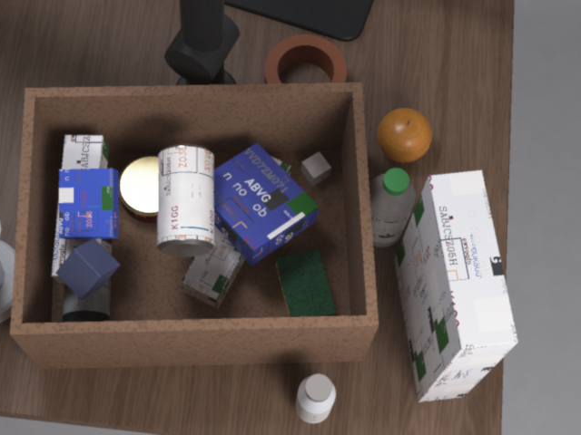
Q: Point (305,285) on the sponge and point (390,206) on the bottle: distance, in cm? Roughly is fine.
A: 15 centimeters
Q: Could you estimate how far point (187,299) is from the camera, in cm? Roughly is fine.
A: 131 centimeters
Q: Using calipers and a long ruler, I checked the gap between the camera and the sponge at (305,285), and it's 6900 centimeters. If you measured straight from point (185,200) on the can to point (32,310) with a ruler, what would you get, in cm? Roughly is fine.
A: 21 centimeters
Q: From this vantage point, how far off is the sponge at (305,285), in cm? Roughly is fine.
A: It looks closer to 130 centimeters, so I'd double-check that 6900 centimeters.
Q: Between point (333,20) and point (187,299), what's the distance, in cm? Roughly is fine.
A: 45 centimeters
